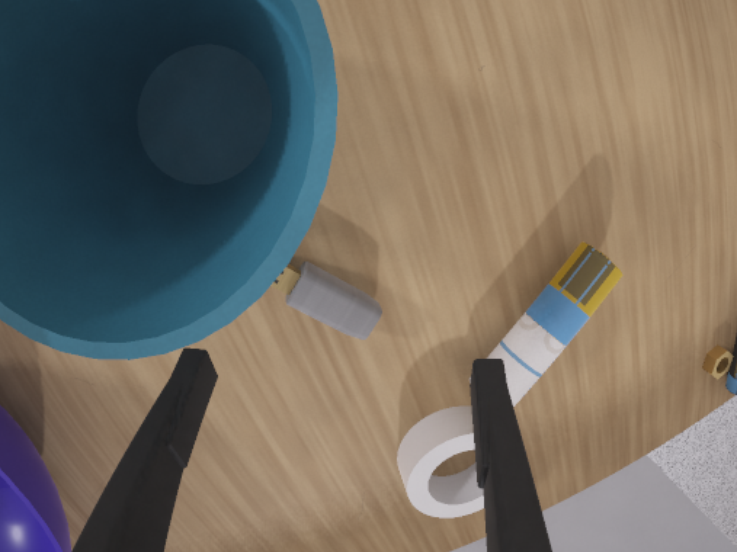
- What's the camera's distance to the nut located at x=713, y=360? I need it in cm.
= 20.4
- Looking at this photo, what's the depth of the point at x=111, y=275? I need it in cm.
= 8.4
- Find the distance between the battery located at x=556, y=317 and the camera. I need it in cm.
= 16.1
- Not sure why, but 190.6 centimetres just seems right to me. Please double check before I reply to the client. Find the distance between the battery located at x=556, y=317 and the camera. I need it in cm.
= 16.1
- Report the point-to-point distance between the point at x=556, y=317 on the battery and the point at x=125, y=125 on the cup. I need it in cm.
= 15.7
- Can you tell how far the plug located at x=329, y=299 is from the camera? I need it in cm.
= 15.1
